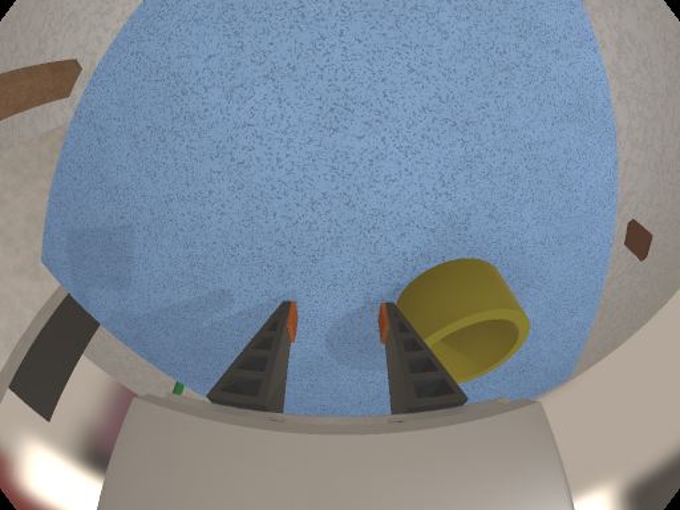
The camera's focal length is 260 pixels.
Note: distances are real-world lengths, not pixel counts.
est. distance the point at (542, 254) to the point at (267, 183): 20.5 centimetres.
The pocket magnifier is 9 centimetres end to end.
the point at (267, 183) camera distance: 13.2 centimetres.
